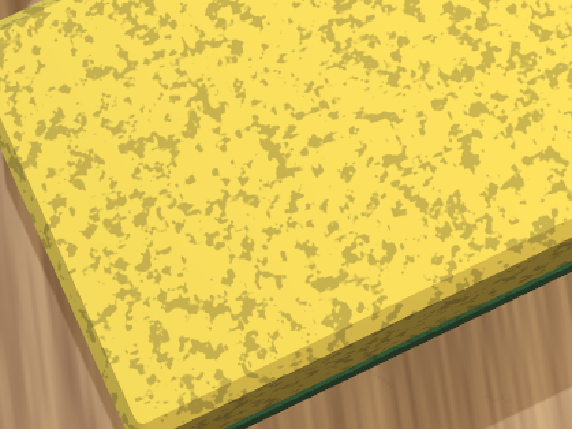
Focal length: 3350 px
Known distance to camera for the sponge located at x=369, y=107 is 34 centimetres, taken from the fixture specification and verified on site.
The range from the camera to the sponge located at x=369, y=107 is 34 centimetres.
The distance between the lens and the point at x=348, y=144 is 33.9 centimetres.
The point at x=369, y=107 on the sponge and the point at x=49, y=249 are 3.6 centimetres apart.
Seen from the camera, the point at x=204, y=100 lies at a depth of 34.3 centimetres.
